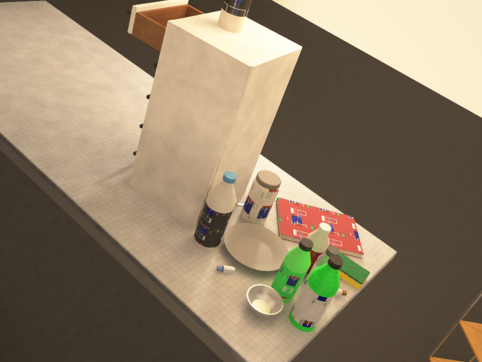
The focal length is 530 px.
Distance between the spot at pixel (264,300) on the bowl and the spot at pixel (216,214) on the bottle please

0.23 m

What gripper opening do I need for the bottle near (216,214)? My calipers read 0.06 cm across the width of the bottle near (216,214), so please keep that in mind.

About 0.06 m, going by the photo. Is 0.06 cm a typo?

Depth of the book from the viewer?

1.51 m

